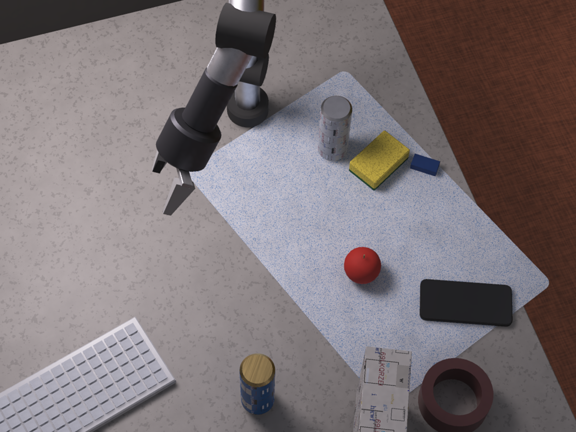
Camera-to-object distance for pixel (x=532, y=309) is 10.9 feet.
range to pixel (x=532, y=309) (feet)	10.9
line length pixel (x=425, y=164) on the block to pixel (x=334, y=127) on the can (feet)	0.8
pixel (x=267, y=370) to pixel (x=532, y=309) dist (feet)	4.4
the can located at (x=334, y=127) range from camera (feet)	8.2
